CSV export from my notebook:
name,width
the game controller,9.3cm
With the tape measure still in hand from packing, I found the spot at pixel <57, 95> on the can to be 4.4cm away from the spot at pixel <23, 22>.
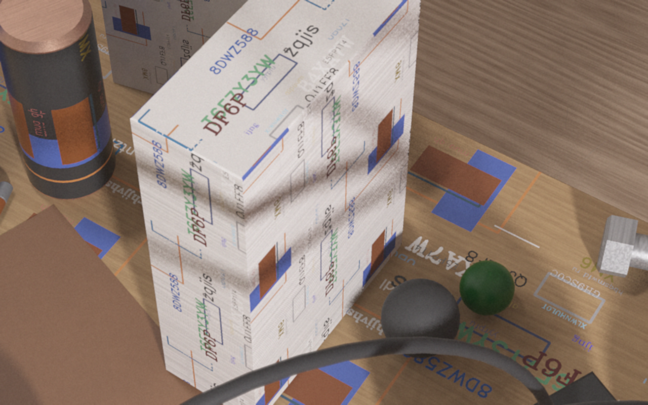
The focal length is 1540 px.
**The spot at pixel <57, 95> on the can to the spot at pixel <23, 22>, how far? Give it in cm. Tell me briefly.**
No need to estimate: it's 4.4cm.

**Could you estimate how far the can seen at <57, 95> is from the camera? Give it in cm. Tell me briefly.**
The depth is 82.2cm.

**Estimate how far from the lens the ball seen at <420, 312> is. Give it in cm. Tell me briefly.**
Depth: 80.5cm.

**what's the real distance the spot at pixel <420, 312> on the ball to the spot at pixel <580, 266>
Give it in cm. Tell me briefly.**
11.9cm

